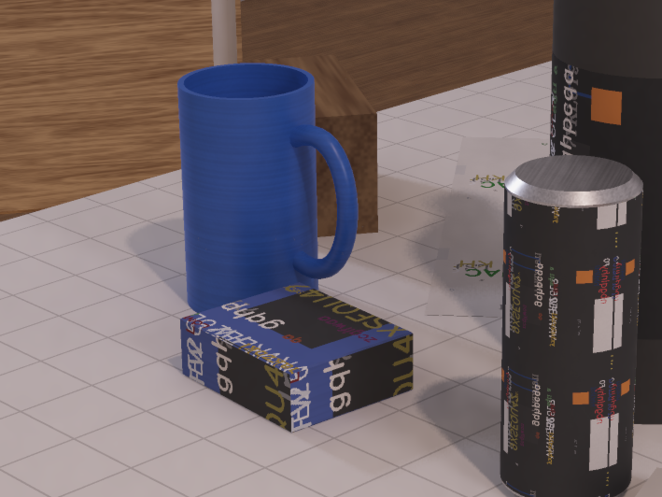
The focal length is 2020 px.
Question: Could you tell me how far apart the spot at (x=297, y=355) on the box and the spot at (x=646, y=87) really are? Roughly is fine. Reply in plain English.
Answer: Roughly 0.19 m in a straight line.

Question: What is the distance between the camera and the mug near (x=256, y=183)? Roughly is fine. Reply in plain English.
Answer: 0.97 m or so.

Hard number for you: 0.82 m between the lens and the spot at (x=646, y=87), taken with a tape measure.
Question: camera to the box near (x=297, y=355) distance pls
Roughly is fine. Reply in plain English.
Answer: 0.88 m.

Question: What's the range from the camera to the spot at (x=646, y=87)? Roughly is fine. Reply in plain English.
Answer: Depth: 0.82 m.

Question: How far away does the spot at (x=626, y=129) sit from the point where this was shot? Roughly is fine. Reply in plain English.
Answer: It's 0.83 m away.

